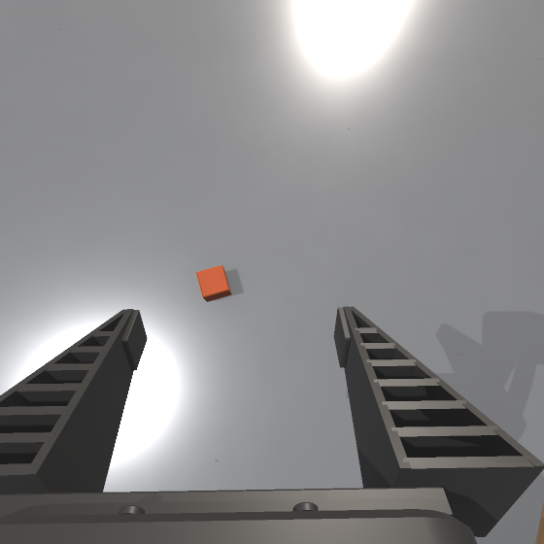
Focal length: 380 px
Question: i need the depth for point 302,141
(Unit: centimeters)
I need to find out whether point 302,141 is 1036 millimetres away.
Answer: around 43.8 centimeters

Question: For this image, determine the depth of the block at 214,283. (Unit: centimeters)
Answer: around 36.9 centimeters

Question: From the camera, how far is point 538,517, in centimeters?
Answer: around 34.4 centimeters

